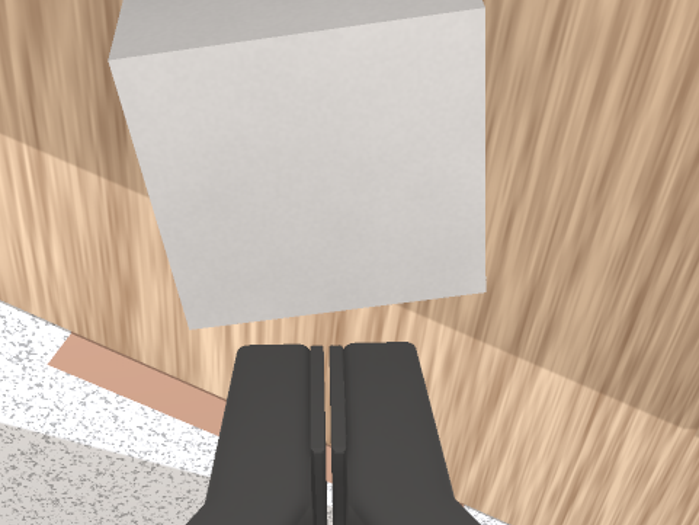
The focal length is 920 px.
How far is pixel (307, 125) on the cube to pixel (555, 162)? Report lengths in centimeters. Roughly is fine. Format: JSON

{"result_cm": 7}

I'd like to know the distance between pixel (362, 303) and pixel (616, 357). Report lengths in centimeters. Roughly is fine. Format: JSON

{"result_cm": 10}

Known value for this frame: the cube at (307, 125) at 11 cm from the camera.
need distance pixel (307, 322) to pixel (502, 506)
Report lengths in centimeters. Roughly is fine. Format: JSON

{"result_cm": 8}

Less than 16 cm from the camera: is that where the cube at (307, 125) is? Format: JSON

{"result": true}

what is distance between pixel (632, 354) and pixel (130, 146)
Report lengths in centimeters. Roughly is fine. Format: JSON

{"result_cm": 12}

